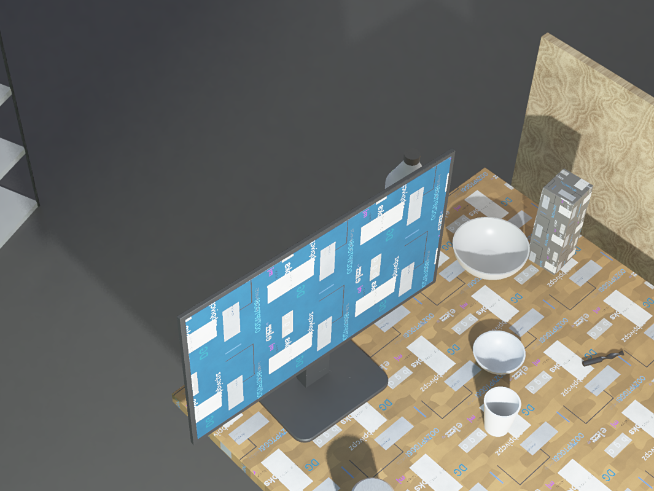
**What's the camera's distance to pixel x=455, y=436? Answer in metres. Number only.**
2.14

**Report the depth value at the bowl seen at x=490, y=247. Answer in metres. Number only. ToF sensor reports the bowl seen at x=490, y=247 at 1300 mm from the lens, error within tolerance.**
1.3

